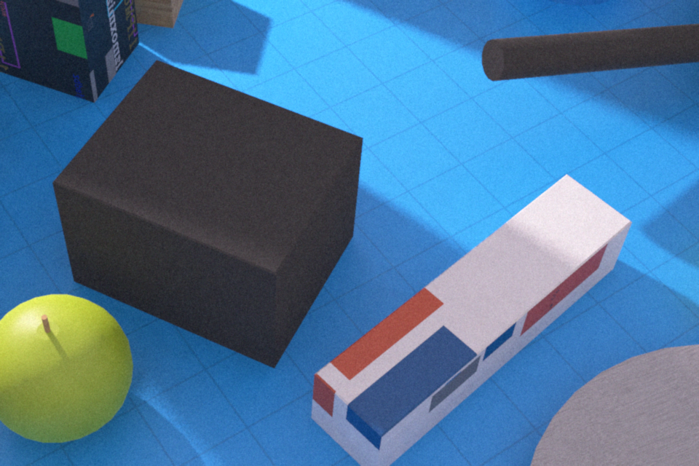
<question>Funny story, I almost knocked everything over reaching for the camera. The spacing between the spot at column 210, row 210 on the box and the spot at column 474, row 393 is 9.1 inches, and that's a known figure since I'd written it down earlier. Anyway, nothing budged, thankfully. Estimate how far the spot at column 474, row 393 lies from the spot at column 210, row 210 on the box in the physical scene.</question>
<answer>9.1 inches.</answer>
